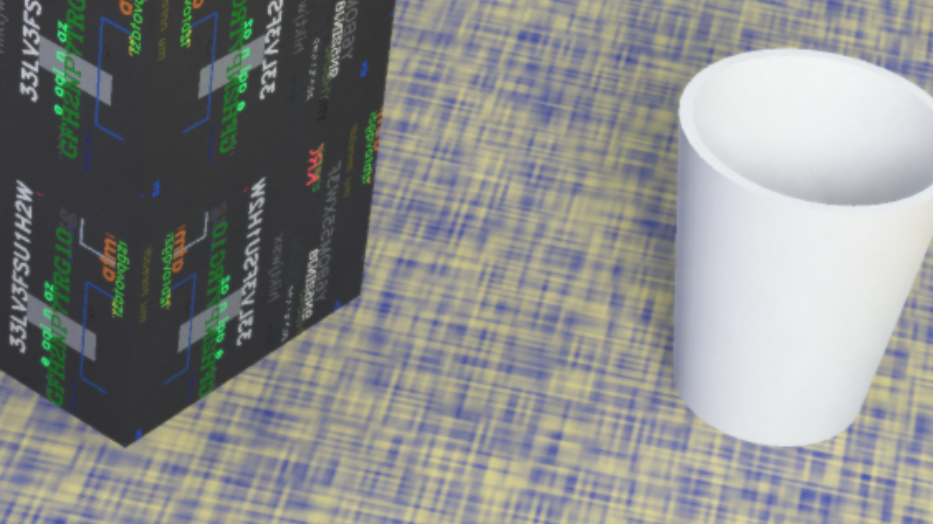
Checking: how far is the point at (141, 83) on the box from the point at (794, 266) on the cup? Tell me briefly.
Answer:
Straight line: 15.2 centimetres.
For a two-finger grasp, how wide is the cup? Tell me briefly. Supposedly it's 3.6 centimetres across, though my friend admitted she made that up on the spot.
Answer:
The cup: about 5.7 centimetres.
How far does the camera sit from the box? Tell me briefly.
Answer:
68.5 centimetres or so.
